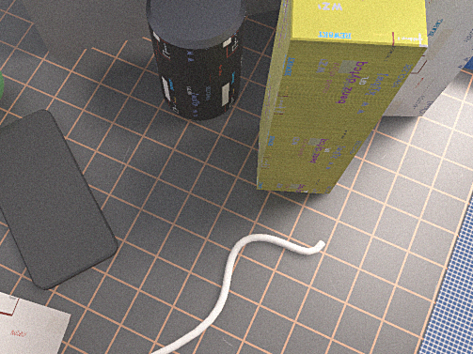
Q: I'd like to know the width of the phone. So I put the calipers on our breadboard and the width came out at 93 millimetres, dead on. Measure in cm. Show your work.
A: Distance from the camera ~ 40.3 cm
Opposite edges: (5, 218), (85, 178)
Apparent size = sqrt((85 - 5)**2 + (218 - 178)**2) = 89 px
Focal length ~ 460 px
Physical size = distance from the camera * apparent size / focal length = 40.3 * 89 / 460 = 7.8 cm
